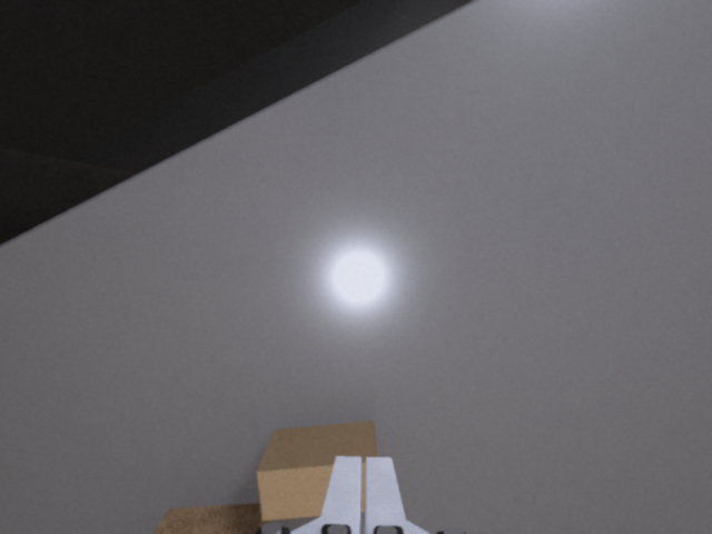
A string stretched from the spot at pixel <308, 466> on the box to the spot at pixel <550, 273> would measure 17.3 cm.
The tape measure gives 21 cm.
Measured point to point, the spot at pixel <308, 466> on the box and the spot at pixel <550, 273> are 21 cm apart.
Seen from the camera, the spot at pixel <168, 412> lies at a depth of 38.7 cm.
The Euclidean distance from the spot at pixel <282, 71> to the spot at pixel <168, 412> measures 108.9 cm.
